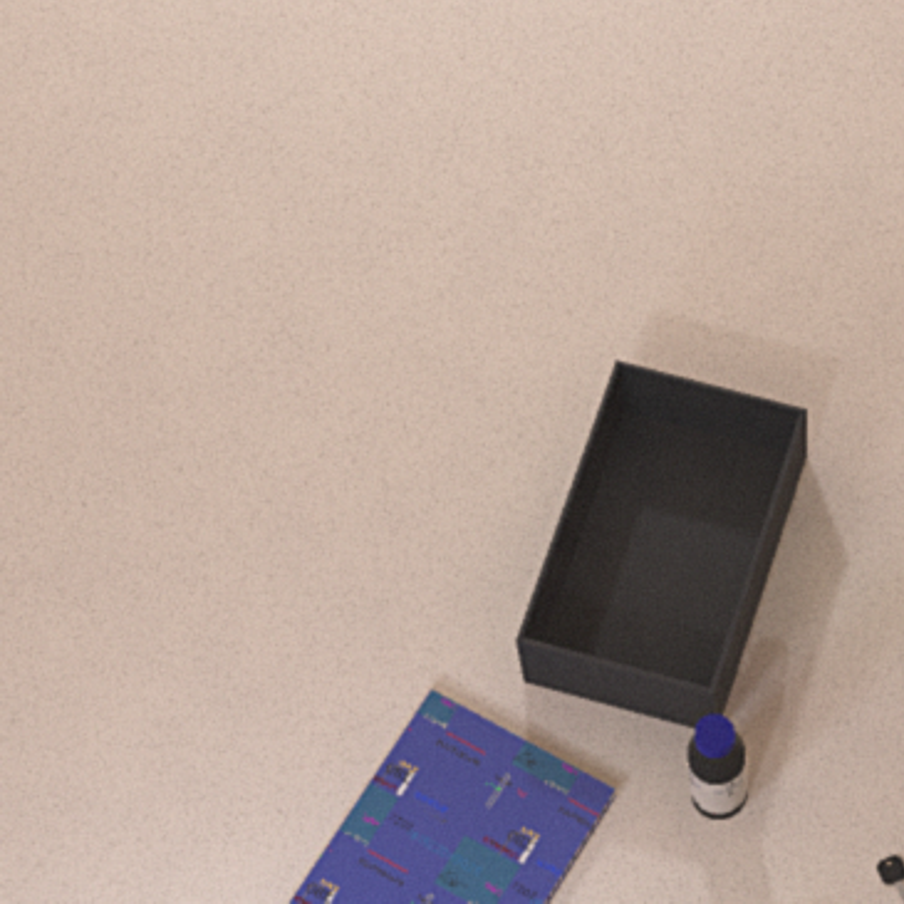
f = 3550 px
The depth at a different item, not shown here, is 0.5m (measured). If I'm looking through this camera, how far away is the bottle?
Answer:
2.65m.
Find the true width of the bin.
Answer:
0.17m.
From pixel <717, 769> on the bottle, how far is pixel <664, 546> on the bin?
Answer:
0.25m.
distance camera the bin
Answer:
2.84m.
